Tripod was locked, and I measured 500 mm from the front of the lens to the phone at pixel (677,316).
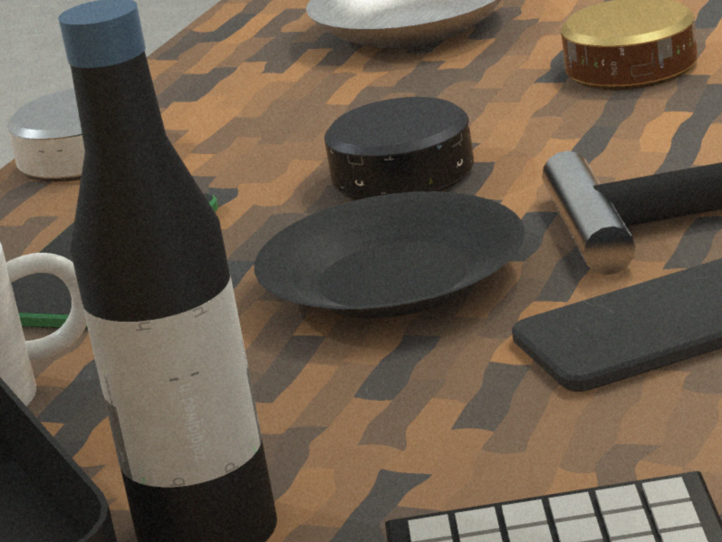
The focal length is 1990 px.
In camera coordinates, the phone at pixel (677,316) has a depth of 500 mm.
